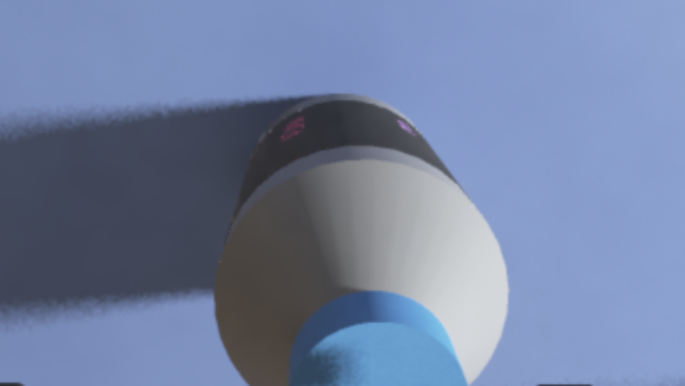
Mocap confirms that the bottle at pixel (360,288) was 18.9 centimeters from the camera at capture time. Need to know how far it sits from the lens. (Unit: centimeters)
18.9cm
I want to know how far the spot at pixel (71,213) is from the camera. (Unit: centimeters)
34.9cm
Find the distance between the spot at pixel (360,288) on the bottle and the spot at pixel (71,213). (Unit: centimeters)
20.6cm
